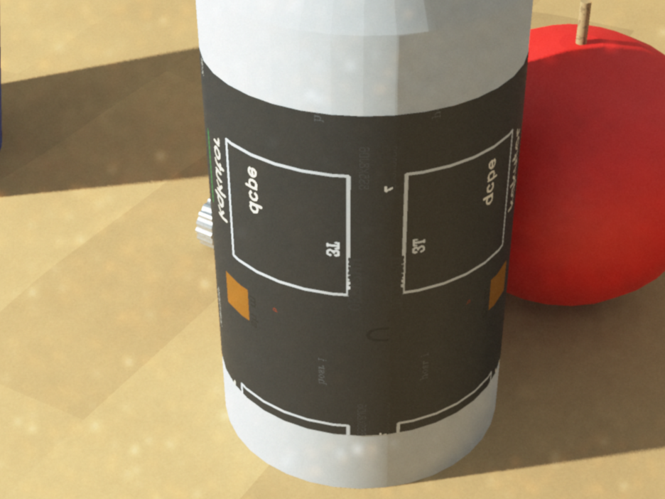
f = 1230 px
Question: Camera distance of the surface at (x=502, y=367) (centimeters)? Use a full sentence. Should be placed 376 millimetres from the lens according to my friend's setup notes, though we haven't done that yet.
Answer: The camera is separated from the surface at (x=502, y=367) by 28.6 centimeters.

